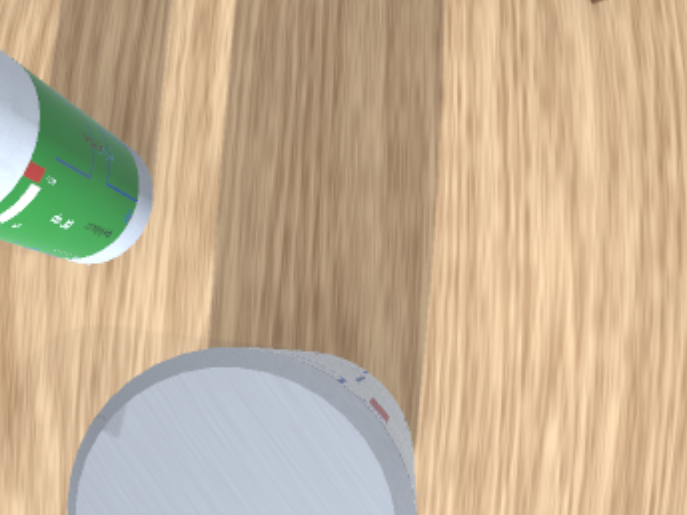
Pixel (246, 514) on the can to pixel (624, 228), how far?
0.172 m

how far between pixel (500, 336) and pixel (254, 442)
0.128 m

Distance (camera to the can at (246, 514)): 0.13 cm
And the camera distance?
It looks closer to 0.133 m, so I'd double-check that 0.13 cm.

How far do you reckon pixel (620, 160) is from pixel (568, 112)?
0.025 m

